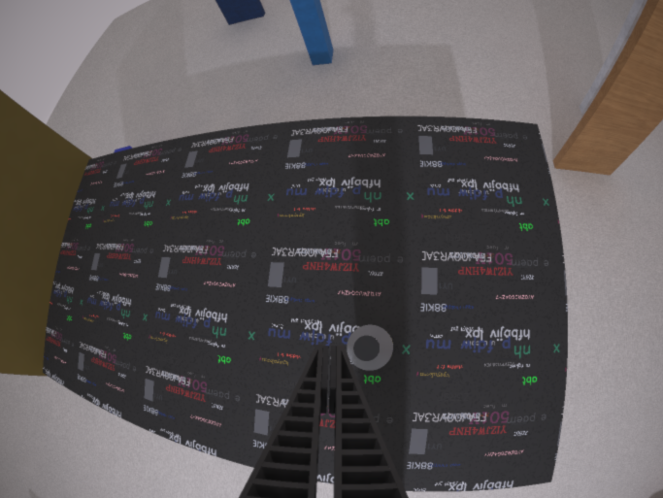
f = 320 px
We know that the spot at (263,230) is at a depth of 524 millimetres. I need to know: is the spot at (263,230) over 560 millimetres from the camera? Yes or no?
No.

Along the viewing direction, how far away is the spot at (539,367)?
373 millimetres.

